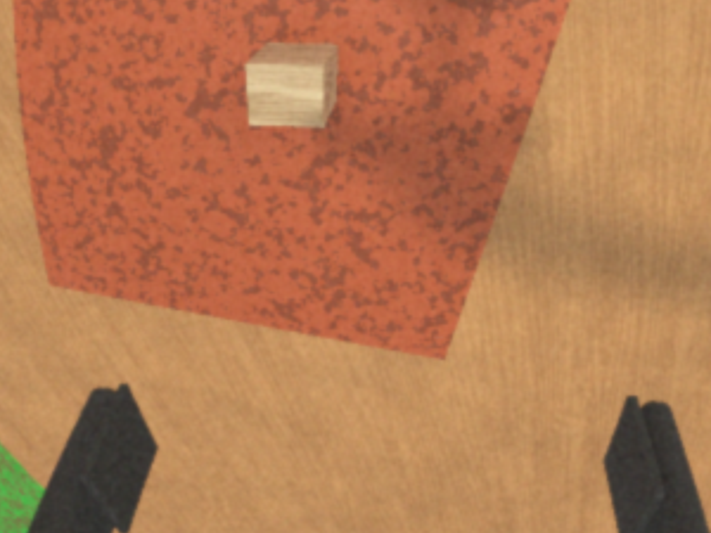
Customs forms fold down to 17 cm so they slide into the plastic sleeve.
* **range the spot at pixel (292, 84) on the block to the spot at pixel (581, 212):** 22.1 cm
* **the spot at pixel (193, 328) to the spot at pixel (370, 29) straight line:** 30.3 cm
